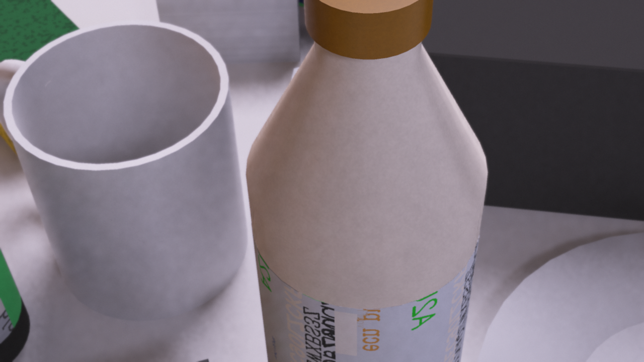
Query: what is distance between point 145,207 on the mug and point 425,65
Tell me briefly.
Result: Estimated: 6.2 inches.
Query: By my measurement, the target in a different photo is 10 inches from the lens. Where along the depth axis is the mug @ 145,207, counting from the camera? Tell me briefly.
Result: 14.1 inches from the camera.
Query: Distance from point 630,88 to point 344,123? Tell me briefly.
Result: ~7.6 inches
